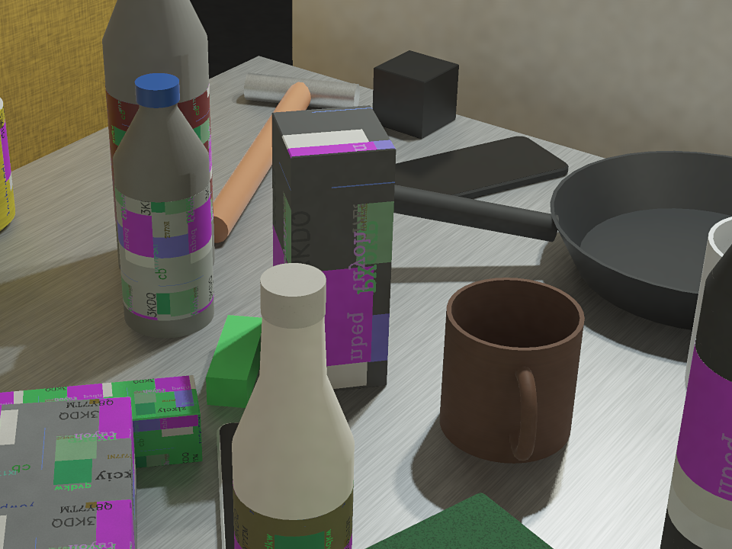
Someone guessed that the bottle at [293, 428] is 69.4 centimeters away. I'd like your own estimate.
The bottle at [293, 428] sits 65.8 centimeters from the camera.
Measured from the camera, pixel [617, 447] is 92.1 centimeters away.
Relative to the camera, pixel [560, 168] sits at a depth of 125.7 centimeters.
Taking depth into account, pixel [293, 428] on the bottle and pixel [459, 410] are 26.1 centimeters apart.
